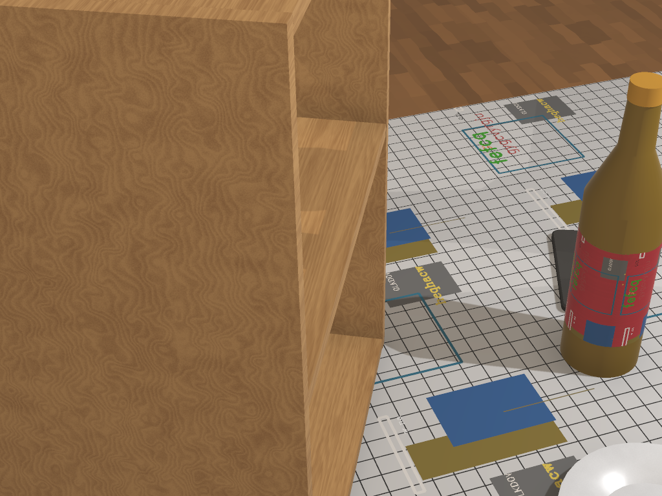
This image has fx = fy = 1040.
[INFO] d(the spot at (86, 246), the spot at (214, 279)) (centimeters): 7.4
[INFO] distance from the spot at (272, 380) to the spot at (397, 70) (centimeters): 288.7
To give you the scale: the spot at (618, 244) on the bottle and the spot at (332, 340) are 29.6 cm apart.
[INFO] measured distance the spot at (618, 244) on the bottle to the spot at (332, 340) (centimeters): 29.6
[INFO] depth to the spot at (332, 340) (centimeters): 103.6
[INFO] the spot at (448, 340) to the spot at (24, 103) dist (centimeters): 61.7
